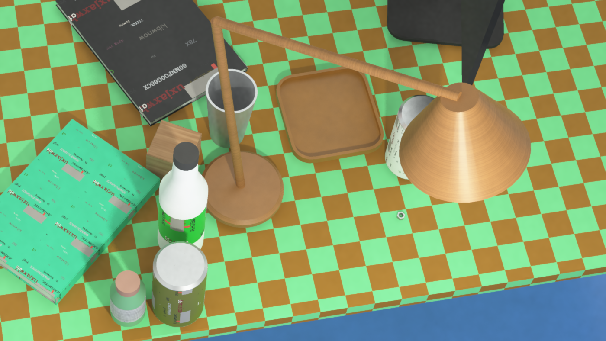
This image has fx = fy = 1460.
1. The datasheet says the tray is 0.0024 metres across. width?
About 0.13 metres, going by the photo. Is 0.0024 metres a typo?
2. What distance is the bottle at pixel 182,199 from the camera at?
about 1.77 metres
